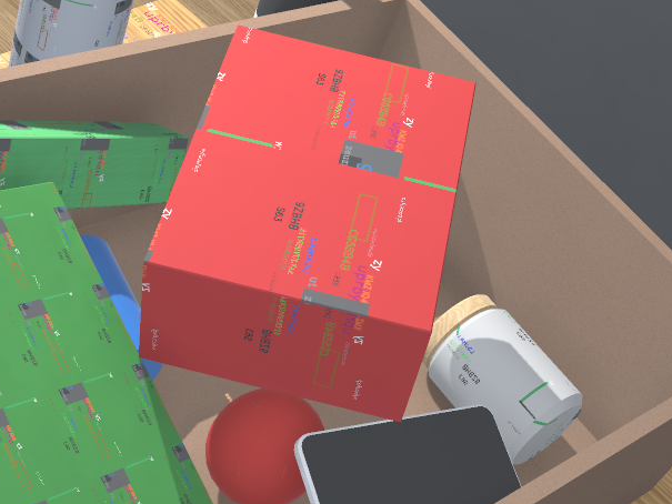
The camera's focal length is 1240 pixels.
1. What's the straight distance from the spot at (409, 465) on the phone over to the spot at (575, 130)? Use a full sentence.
A string stretched from the spot at (409, 465) on the phone to the spot at (575, 130) would measure 55.9 cm.
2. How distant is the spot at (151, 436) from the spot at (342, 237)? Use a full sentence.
The spot at (342, 237) and the spot at (151, 436) are 15.8 cm apart.
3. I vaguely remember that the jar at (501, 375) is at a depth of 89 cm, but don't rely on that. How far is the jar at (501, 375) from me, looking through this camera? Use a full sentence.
The jar at (501, 375) sits 87.2 cm from the camera.
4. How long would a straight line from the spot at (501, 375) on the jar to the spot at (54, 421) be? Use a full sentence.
From the spot at (501, 375) on the jar to the spot at (54, 421) it is 33.5 cm.
